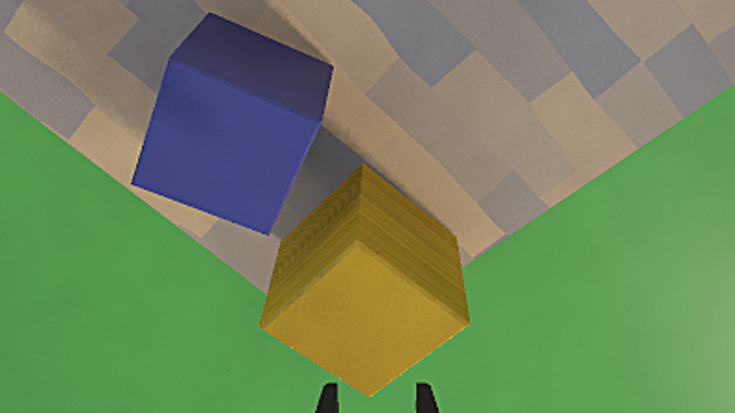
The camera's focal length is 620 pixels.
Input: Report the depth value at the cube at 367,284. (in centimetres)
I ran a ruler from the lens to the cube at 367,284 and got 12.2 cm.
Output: 12.2 cm
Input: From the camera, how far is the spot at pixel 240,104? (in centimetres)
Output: Approx. 10.5 cm
